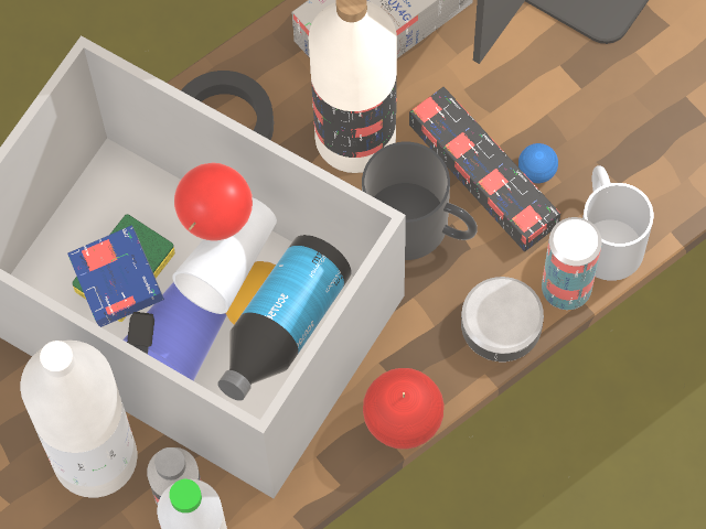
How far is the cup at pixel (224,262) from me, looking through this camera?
About 2.39m.
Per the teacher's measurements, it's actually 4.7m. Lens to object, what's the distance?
4.7m.
